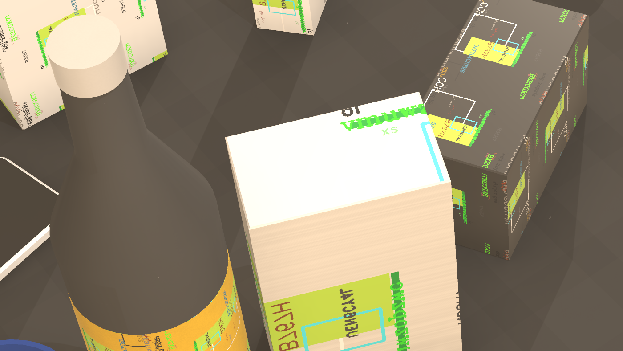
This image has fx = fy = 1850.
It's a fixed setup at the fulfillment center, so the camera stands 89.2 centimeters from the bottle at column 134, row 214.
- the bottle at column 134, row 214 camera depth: 89.2 centimeters
